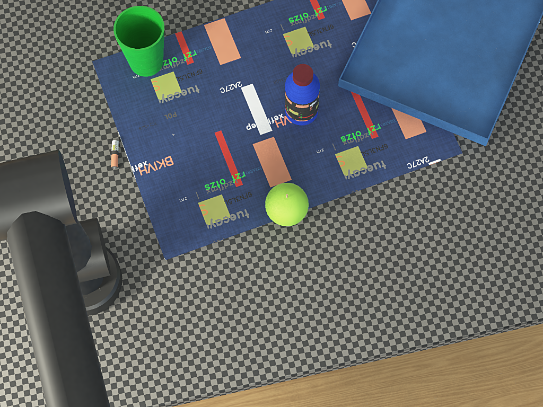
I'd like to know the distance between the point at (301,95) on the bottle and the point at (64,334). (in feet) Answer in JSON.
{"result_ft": 2.2}

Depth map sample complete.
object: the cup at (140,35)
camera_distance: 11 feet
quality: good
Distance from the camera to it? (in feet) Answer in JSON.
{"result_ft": 11}

